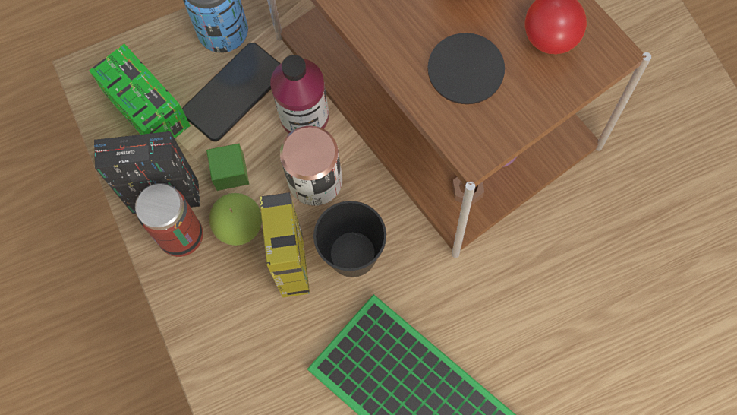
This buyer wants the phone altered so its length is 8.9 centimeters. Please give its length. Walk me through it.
Distance ≈ 137.8 cm
Endpoints: (196, 128), (269, 55)
Size in pixels = √((269 − 196)² + (128 − 55)²) = 103 px
Focal length ≈ 980 px
Physical size = distance × size in pixels ÷ focal length = 137.8 × 103 ÷ 980 = 14.5 cm
